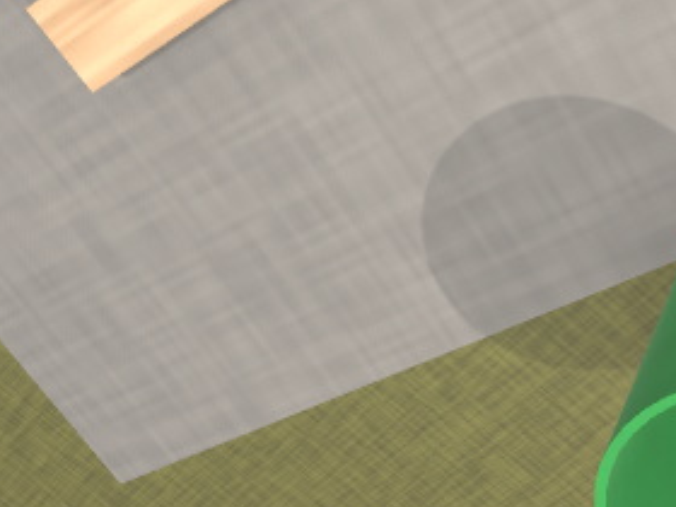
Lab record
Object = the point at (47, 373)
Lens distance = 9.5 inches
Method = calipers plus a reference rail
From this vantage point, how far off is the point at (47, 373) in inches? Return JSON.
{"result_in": 9.5}
